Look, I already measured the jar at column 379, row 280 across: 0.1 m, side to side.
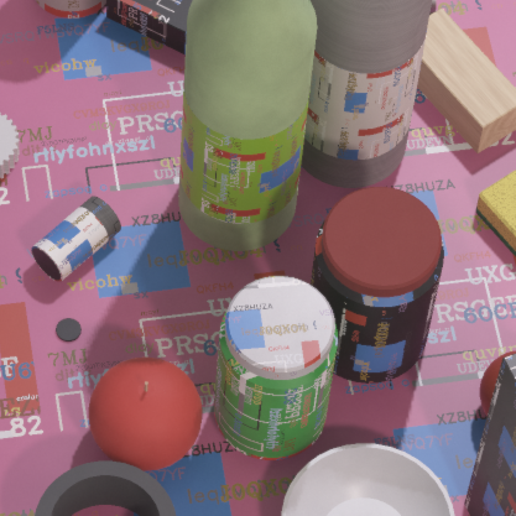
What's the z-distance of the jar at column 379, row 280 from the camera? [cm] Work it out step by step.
Physical size ≈ 10.0 cm (from the question)
Edge pixels: (312, 276), (436, 293)
Apparent size = √((436 - 312)² + (293 - 276)²) = 125 px
Focal length ≈ 2850 px
Depth = focal length · physical size / apparent size = 2850 · 10.0 / 125 = 228.0 cm
